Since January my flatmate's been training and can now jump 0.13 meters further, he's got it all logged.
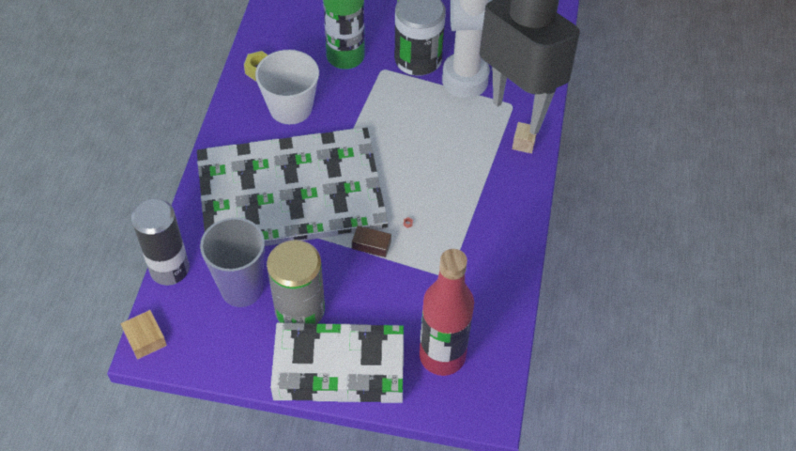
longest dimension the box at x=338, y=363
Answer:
0.16 meters
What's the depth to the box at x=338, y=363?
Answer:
1.3 meters
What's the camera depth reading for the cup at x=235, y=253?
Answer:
1.38 meters
